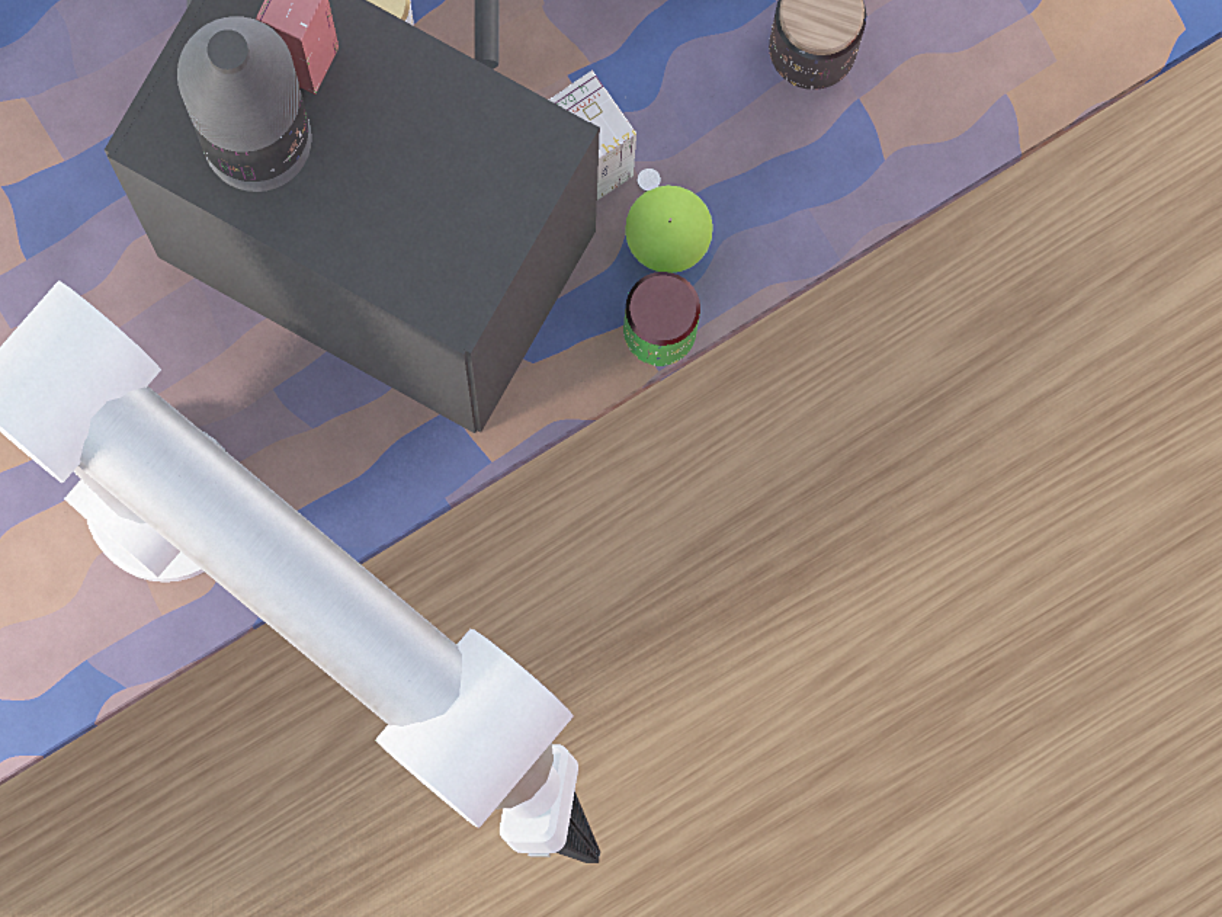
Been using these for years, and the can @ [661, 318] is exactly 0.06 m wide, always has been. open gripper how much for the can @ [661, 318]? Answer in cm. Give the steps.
Real size ≈ 6.0 cm (as stated)
So the width is 6.0 cm.
